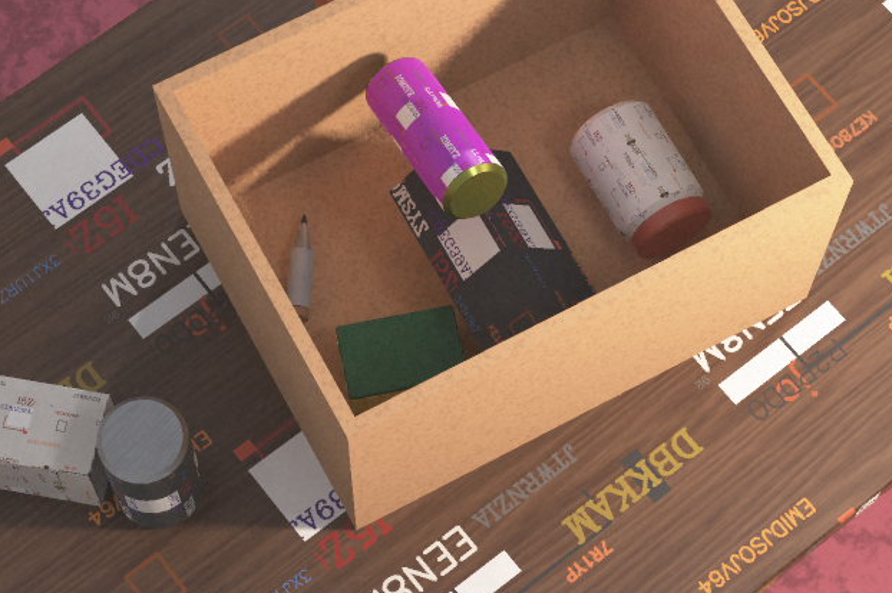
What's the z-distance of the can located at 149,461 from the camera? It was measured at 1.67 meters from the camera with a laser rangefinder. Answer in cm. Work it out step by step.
Distance ≈ 167.0 cm (from the question)
So the depth is 167.0 cm.
